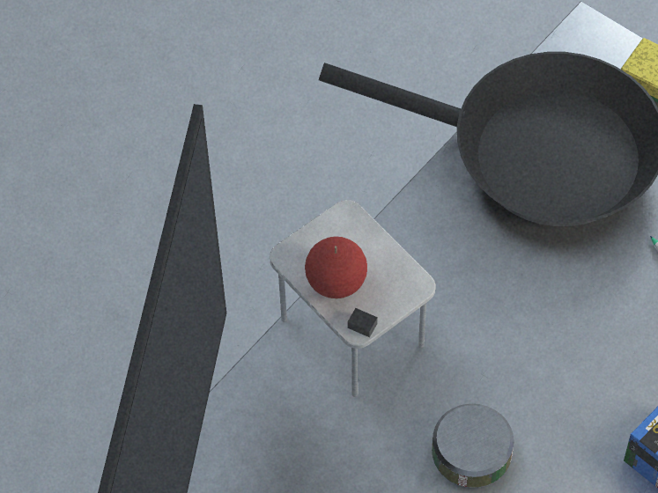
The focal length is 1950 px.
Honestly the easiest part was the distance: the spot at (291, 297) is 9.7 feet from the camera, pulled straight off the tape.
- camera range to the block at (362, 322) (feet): 6.5
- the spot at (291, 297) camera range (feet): 9.7
